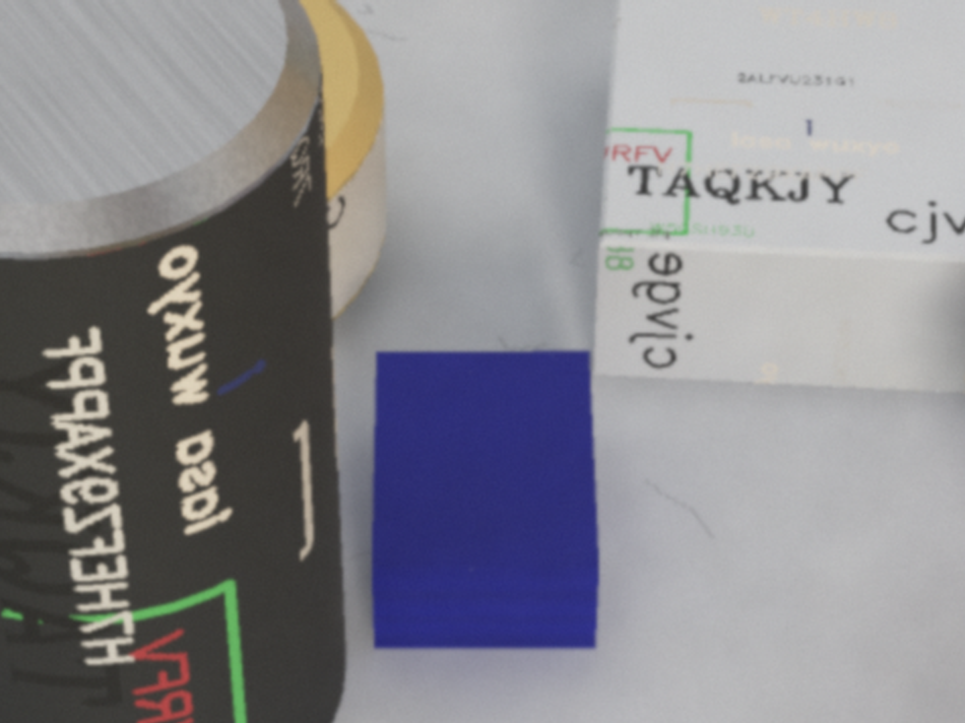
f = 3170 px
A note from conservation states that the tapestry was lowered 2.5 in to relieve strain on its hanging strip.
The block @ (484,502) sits 18.7 in from the camera.
